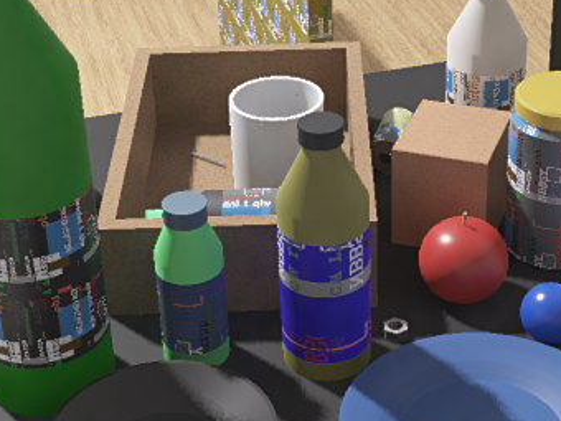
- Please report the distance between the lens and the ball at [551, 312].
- About 953 mm
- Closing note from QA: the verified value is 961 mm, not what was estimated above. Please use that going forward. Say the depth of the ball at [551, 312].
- 961 mm
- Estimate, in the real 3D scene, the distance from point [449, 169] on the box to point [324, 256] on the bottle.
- About 183 mm
